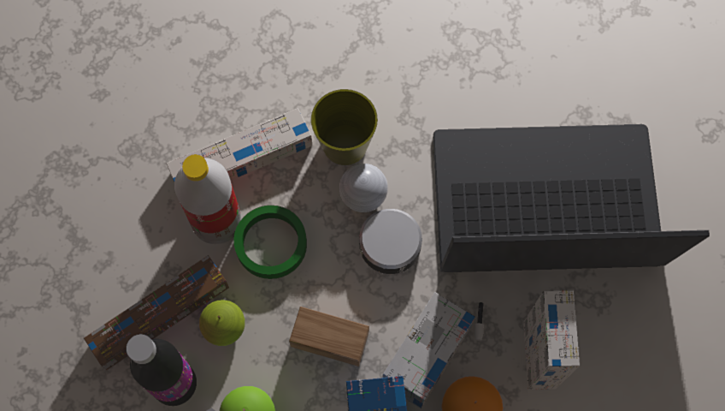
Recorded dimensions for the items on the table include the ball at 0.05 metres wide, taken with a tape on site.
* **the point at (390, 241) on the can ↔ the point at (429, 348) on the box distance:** 0.13 metres
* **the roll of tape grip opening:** 0.08 metres
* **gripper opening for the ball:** 0.05 metres
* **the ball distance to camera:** 1.1 metres
